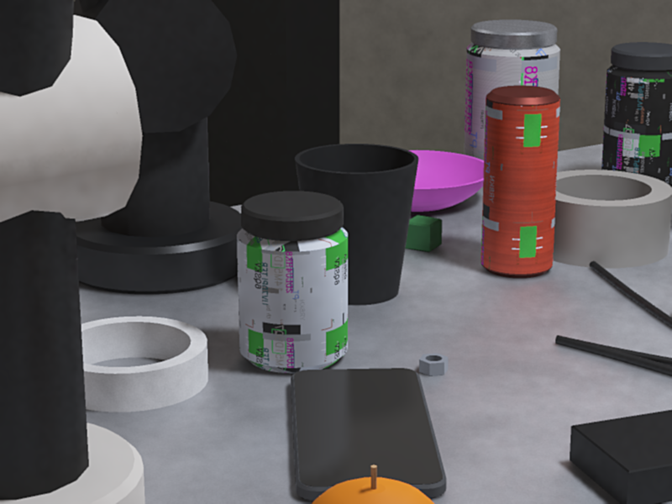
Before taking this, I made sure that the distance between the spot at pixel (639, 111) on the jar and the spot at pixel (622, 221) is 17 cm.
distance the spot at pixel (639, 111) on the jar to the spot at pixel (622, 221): 17 cm
